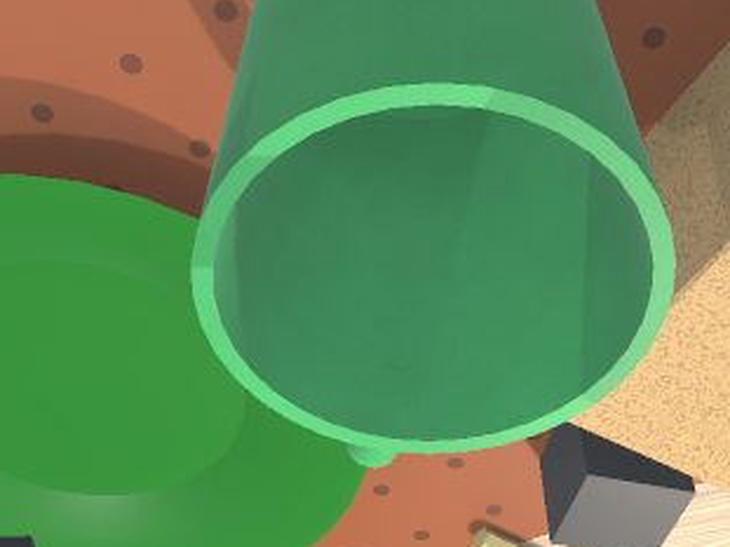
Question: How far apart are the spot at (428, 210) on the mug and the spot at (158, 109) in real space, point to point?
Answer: Measured in 3D, the distance from the spot at (428, 210) on the mug to the spot at (158, 109) is 0.073 metres.

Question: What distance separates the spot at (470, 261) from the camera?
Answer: The spot at (470, 261) is at a depth of 0.199 metres.

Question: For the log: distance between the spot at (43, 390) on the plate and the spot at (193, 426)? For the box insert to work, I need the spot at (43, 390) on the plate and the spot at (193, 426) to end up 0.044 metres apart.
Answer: The 3D distance between the spot at (43, 390) on the plate and the spot at (193, 426) comes to 0.043 metres.

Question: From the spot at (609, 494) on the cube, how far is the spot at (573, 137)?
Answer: The spot at (609, 494) on the cube and the spot at (573, 137) are 0.175 metres apart.

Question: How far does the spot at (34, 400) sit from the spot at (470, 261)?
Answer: The distance from the spot at (470, 261) to the spot at (34, 400) is 0.159 metres.

